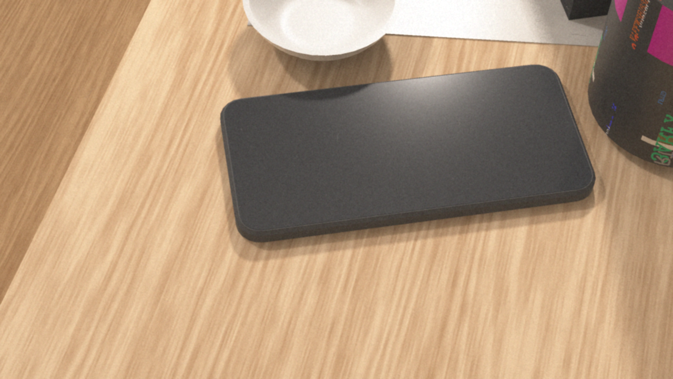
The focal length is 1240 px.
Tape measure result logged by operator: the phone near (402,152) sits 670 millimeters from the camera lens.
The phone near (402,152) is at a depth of 670 millimeters.
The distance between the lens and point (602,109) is 677 millimeters.
